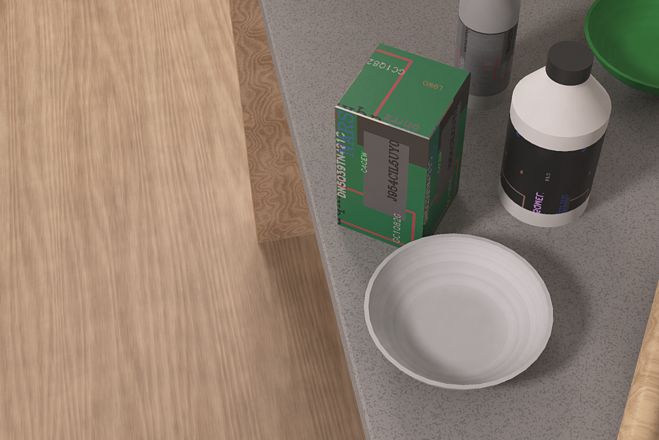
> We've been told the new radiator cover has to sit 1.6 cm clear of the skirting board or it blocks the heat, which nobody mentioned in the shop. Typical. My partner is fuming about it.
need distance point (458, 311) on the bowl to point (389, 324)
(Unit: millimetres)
roughly 51 mm
